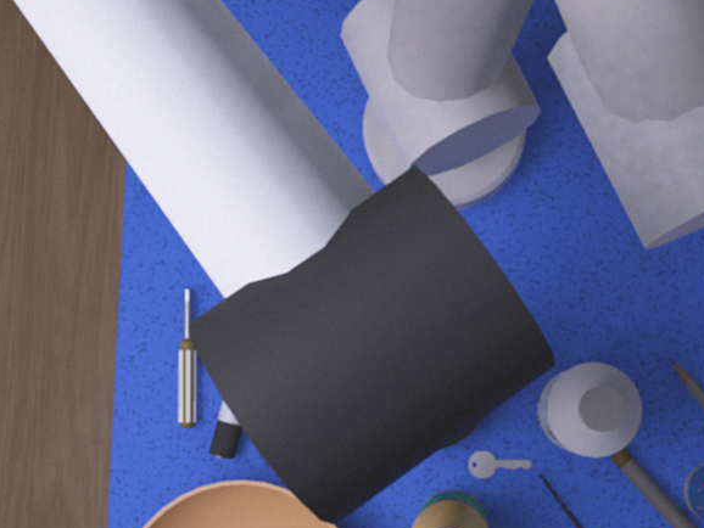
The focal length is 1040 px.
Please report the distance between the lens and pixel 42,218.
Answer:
Approx. 156.2 cm
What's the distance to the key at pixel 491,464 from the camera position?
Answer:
Approx. 82.3 cm
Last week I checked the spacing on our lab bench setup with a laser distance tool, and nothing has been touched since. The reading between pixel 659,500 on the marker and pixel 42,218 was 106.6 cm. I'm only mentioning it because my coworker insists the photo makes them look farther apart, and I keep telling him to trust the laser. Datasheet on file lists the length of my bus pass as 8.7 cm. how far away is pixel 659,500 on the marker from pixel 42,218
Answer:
106.6 cm
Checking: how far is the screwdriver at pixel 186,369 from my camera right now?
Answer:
Approx. 85.1 cm
